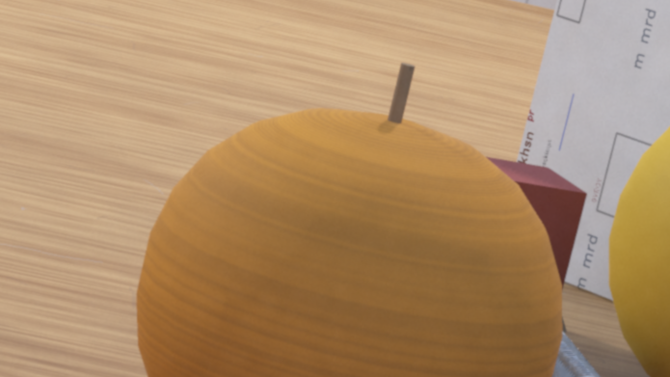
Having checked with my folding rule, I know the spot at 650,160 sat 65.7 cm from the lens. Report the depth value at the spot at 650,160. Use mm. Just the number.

657

